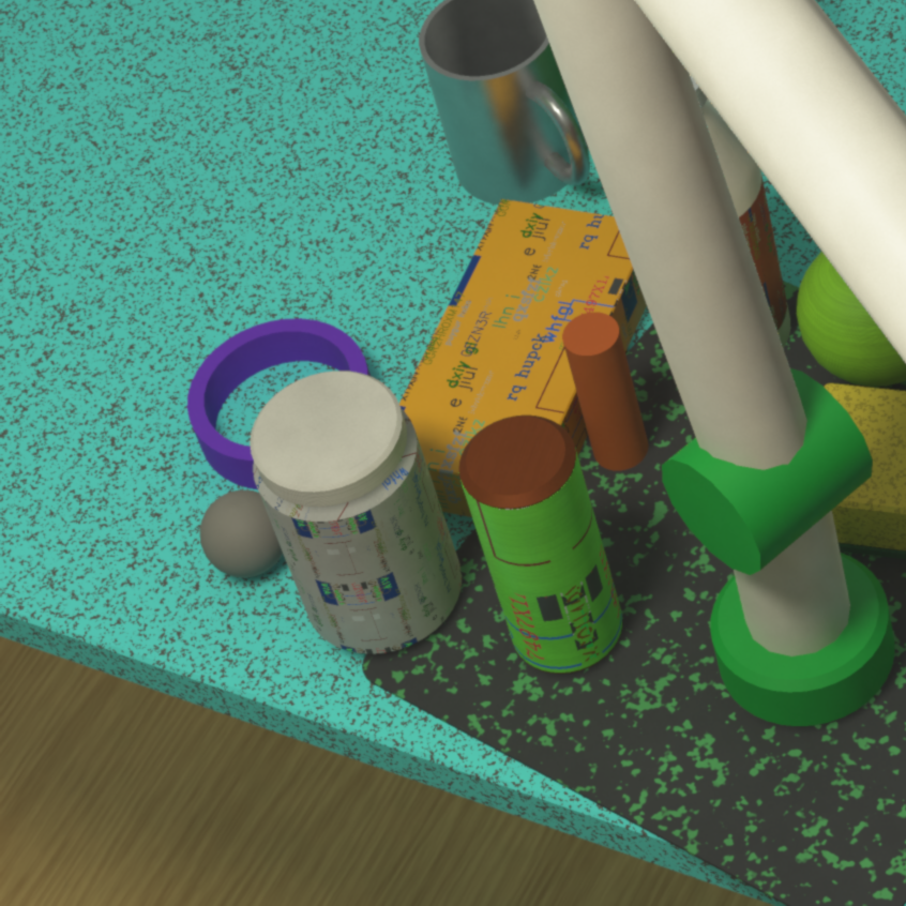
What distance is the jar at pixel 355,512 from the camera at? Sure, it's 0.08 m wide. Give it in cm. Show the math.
Physical size ≈ 8.0 cm (as stated)
Edges: (278, 542), (432, 482)
Size in pixels = √((432 − 278)² + (542 − 482)²) = 165 px
Focal length ≈ 3470 px
Distance = focal length × physical size / size in pixels = 3470 × 8.0 / 165 = 168.2 cm
